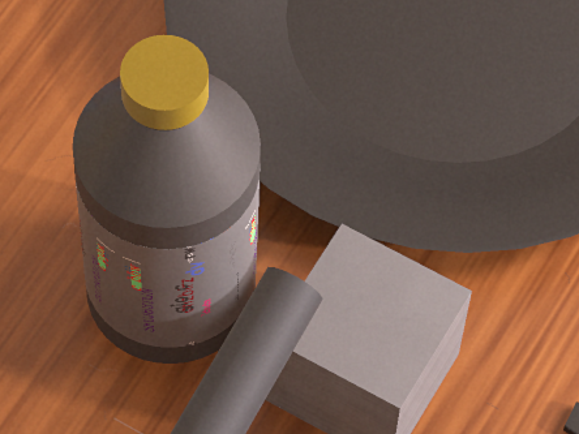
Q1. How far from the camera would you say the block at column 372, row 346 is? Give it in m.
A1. 0.923 metres.

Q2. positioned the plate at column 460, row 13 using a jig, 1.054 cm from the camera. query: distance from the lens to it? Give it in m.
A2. Roughly 1.054 metres. The 1.054 cm figure must have the wrong number or unit.

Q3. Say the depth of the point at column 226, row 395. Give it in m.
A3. 0.823 metres.

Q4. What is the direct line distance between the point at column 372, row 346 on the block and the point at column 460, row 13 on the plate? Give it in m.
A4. 0.191 metres.

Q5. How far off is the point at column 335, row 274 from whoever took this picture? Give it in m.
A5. 0.936 metres.

